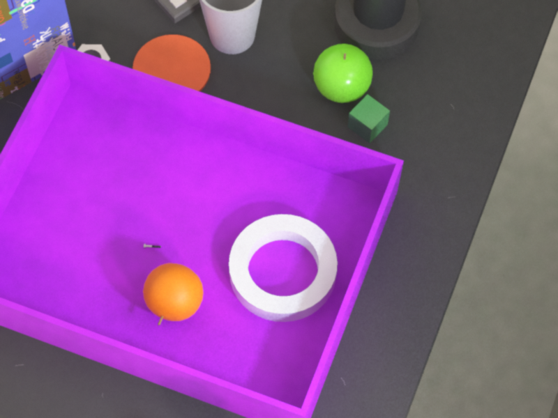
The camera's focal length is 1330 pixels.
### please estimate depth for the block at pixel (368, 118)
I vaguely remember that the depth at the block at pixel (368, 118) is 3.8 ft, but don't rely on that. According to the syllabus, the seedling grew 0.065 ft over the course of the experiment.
~4.8 ft

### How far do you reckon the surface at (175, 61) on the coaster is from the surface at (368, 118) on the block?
~0.8 ft

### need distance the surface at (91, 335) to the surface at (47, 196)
~0.7 ft

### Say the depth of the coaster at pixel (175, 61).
~5 ft

